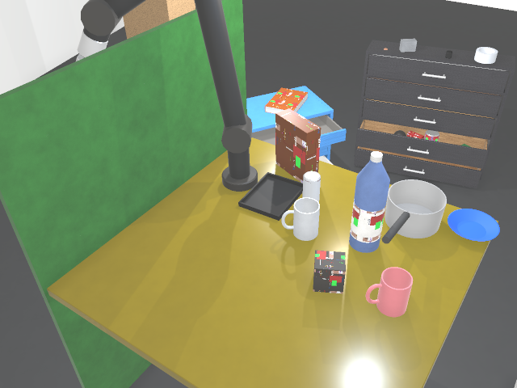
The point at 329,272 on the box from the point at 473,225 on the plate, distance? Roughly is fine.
54 cm.
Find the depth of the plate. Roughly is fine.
153 cm.
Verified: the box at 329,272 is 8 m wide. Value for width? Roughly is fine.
That 8 m doesn't fit this picture. I'd estimate 8 cm.
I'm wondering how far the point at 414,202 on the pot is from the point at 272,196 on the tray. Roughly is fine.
46 cm.
